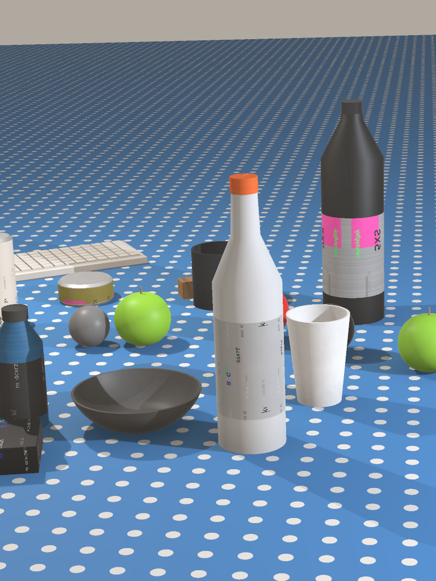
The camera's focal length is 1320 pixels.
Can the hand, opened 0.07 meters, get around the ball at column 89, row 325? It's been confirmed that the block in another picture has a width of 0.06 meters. Yes
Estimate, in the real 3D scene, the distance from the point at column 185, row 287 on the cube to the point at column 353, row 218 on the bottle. 0.32 meters
